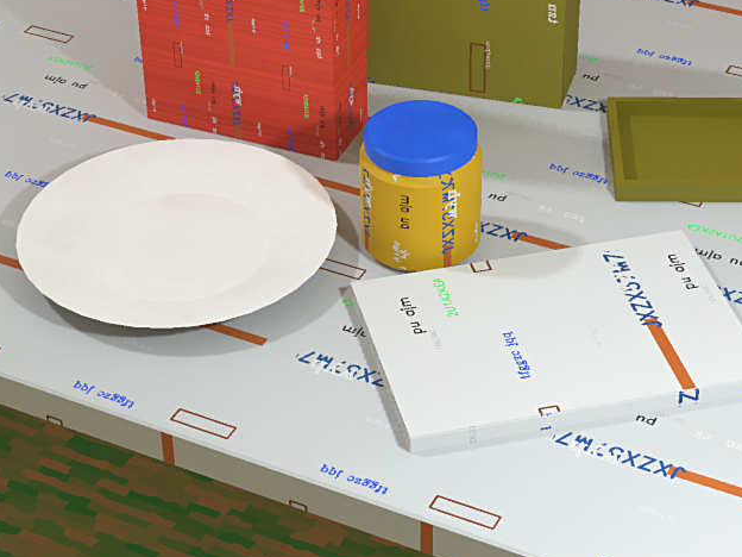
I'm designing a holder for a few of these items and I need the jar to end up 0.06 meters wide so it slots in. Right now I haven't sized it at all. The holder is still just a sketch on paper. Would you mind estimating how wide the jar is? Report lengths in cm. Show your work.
Distance ≈ 140.5 cm
Endpoints: (360, 186), (480, 186)
Span in pixels = 480 - 360 = 120 px
Focal length ≈ 2040 px
Real span = distance × span in pixels / focal length = 140.5 × 120 / 2040 = 8.3 cm
